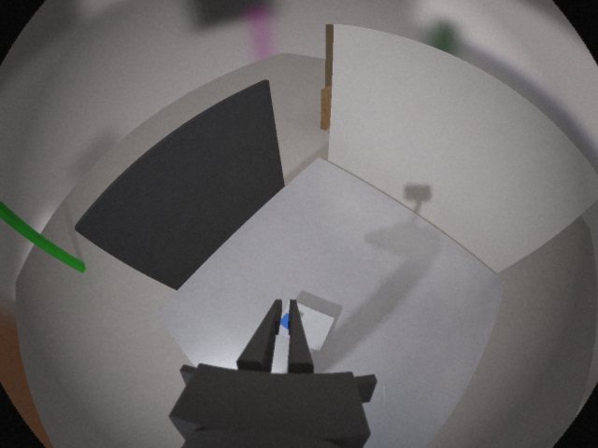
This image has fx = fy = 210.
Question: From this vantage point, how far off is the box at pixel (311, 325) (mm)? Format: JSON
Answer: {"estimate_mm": 381}

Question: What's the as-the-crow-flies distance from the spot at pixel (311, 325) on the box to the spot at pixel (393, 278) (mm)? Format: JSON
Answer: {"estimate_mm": 234}

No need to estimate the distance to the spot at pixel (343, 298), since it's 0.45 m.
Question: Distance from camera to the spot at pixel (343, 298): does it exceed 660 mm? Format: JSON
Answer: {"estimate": false}

